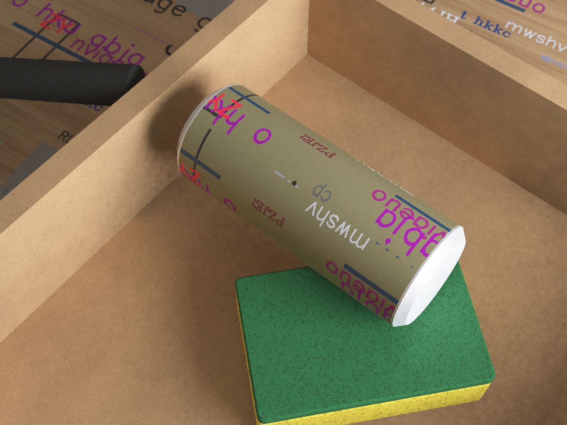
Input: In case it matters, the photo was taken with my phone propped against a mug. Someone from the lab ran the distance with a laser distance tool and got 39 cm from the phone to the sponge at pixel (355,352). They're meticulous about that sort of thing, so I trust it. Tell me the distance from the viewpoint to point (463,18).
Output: 55.1 cm
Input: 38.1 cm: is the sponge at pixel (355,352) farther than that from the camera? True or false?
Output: true
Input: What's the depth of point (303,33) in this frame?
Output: 50.9 cm
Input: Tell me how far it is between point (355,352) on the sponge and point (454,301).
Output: 5.8 cm
